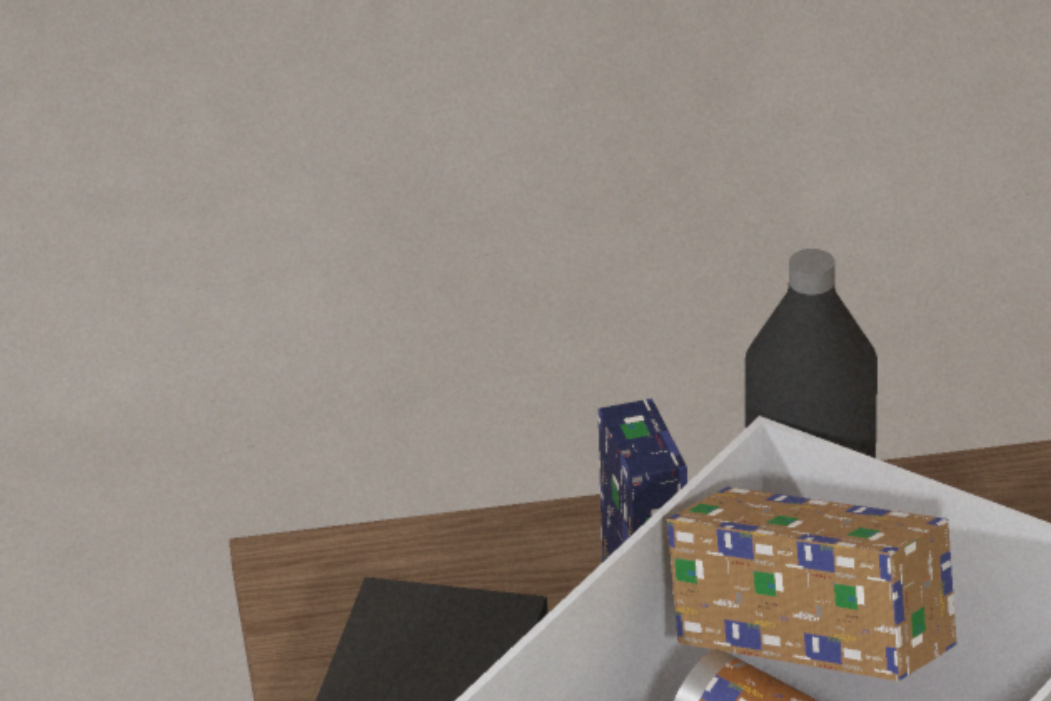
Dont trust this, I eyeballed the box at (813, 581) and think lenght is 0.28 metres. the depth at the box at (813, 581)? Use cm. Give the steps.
True size ~ 18.3 cm
Edge pixels: (671, 563), (953, 604)
Size in the image = sqrt((953 - 671)**2 + (604 - 563)**2) = 285 px
Focal length ~ 4430 px
Distance from the camera = focal length * true size / size in the image = 4430 * 18.3 / 285 = 284.5 cm
